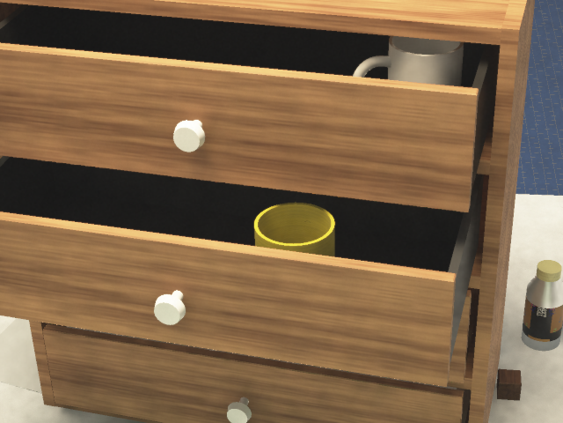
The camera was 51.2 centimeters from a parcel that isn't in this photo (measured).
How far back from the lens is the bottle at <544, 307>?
140.3 centimeters from the camera.
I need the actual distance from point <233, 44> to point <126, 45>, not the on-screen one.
I get 12.4 centimeters.
